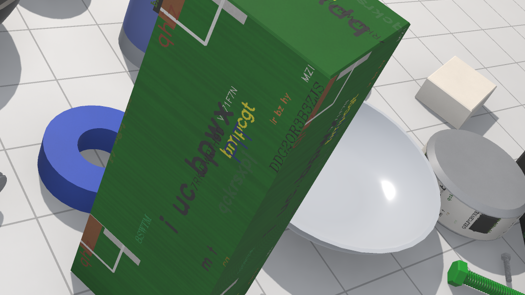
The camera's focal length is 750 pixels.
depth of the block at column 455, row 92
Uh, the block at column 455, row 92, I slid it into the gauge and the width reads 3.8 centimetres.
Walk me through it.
True span = 3.8 cm (given)
Edge pixels: (432, 73), (478, 108)
Apparent span = √((478 − 432)² + (108 − 73)²) = 58 px
Distance from the camera = focal length × true span / apparent span = 750 × 3.8 / 58 = 49.1 cm
